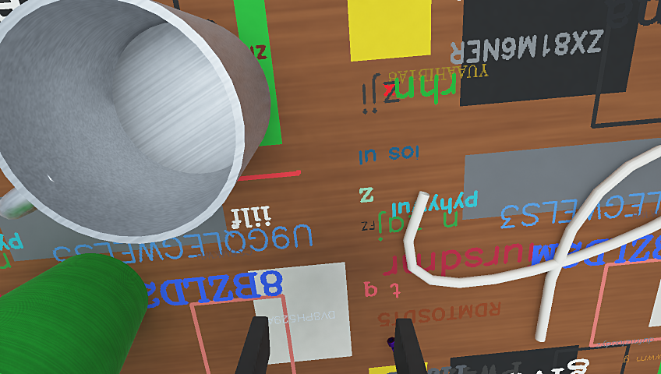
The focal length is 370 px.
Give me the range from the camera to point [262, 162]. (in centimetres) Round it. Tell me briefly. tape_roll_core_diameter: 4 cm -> Somewhere near 22 cm.
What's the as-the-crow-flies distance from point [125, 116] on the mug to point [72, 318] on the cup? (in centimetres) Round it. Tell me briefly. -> Estimated: 11 cm.
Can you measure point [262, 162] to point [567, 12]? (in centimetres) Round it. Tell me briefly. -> Around 19 cm.
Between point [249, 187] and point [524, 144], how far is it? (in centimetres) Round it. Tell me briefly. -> approx 17 cm
